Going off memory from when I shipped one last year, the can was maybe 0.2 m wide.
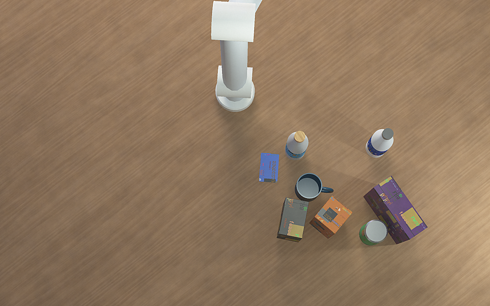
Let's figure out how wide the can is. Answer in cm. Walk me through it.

Distance ~ 251.6 cm
Endpoints: (368, 222), (378, 243)
Apparent span = sqrt((378 - 368)**2 + (243 - 222)**2) = 23 px
Focal length ~ 900 px
Real span = distance * apparent span / focal length = 251.6 * 23 / 900 = 6.4 cm
